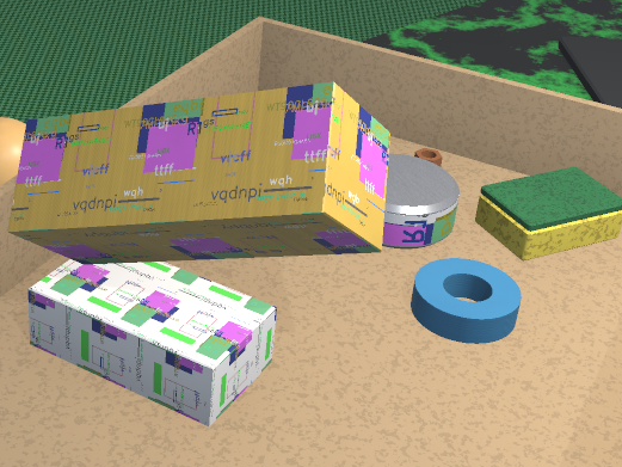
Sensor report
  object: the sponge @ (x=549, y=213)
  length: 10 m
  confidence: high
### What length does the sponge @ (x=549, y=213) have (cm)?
It looks closer to 10.1 cm, so I'd double-check that 10 m.

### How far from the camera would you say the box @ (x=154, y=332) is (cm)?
approximately 63.9 cm

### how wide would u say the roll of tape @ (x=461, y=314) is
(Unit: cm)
approximately 6.6 cm

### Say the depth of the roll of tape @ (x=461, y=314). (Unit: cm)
approximately 71.3 cm

